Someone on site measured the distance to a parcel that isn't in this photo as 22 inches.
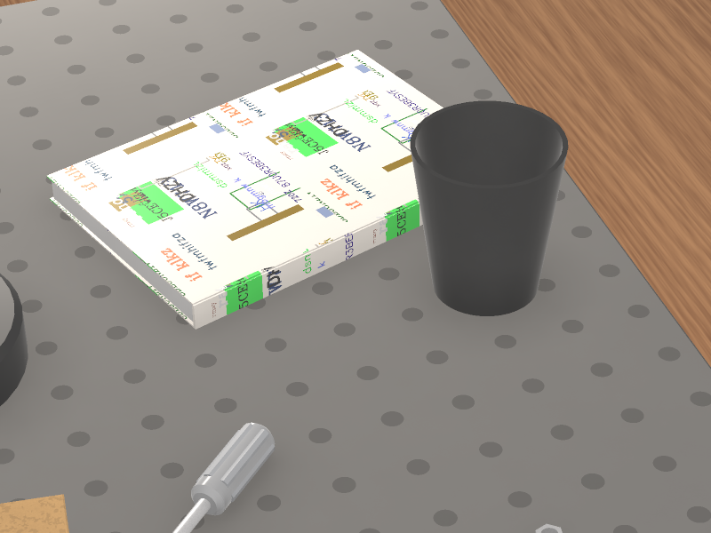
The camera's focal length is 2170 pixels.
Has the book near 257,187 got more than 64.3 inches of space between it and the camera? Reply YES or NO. NO
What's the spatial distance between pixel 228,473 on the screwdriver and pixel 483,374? Pixel 228,473 on the screwdriver and pixel 483,374 are 6.6 inches apart.
